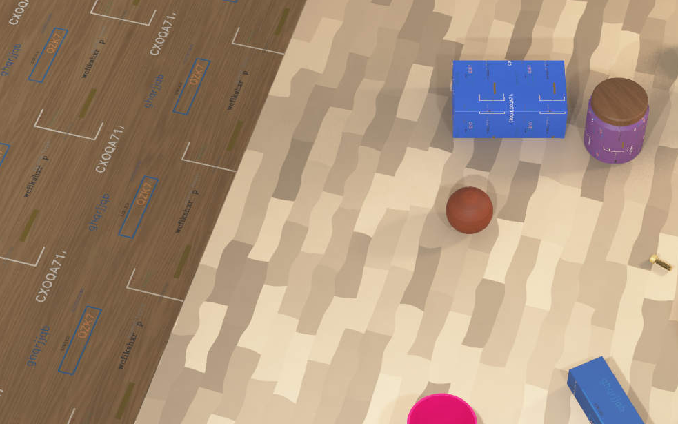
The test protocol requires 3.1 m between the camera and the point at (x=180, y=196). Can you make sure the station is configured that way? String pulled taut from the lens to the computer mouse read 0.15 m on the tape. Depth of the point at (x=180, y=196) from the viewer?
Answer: 3.41 m.
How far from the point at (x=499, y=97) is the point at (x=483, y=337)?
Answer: 0.37 m.
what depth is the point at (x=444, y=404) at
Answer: 2.3 m.
